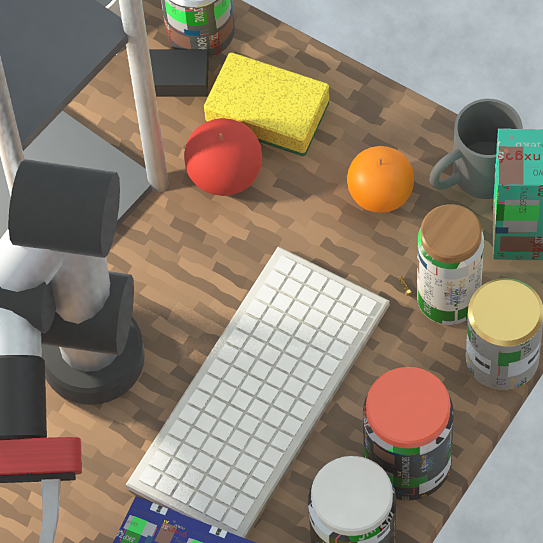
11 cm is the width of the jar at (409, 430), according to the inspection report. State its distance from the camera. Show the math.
True span = 11.0 cm (given)
Edge pixels: (363, 433), (452, 433)
Span in pixels = 452 - 363 = 89 px
Focal length ~ 2850 px
Depth = focal length * true span / span in pixels = 2850 * 11.0 / 89 = 352.2 cm
